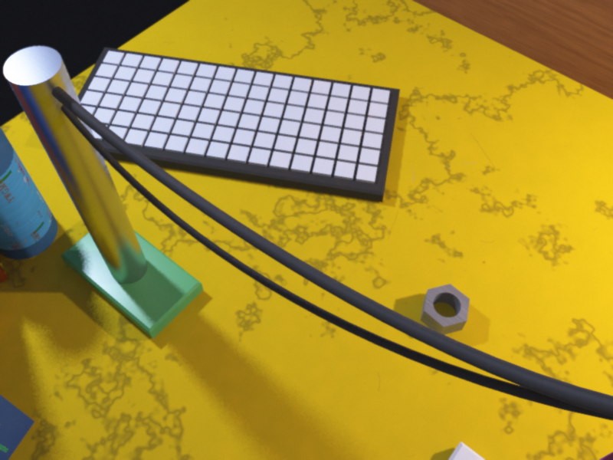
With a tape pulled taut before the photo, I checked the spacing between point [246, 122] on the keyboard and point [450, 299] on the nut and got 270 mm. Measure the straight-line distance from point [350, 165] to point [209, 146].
142 mm

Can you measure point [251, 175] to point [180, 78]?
151 mm

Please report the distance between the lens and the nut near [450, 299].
525 mm

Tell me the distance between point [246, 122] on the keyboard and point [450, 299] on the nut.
270 mm

